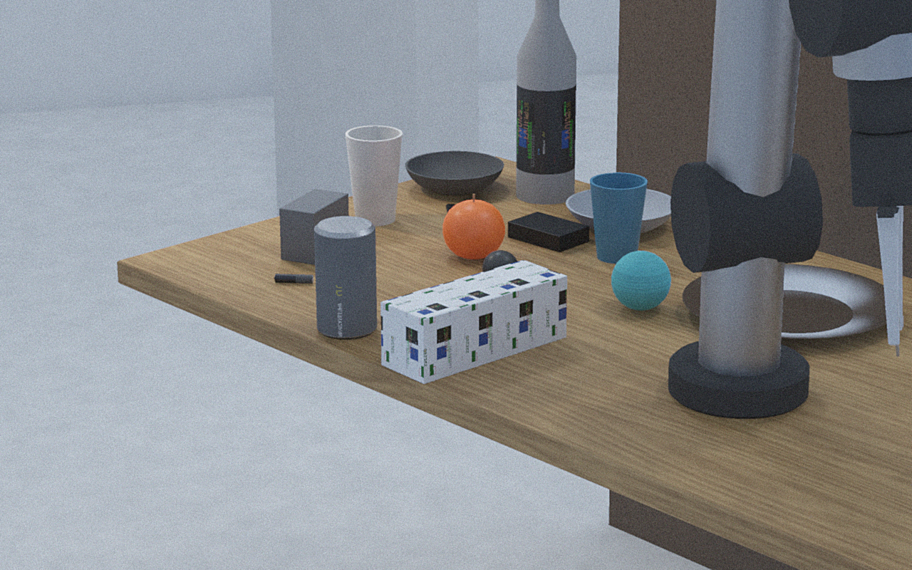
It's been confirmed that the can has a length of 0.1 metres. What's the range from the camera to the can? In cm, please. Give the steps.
True size ≈ 10.0 cm (your figure)
Edges: (344, 216), (346, 339)
Size in the image = √((346 - 344)² + (339 - 216)²) = 123 px
Focal length ≈ 2240 px
Distance from the camera = focal length × true size / size in the image = 2240 × 10.0 / 123 = 182.1 cm
